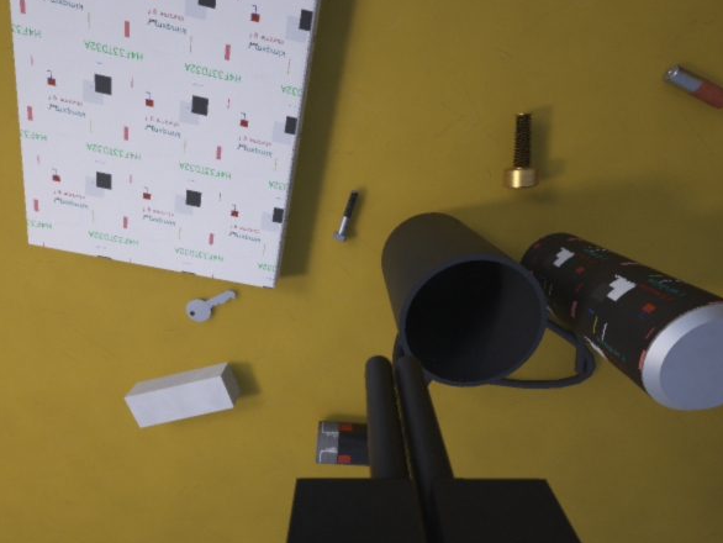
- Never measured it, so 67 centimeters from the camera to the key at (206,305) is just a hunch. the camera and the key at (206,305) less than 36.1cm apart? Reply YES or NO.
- YES.
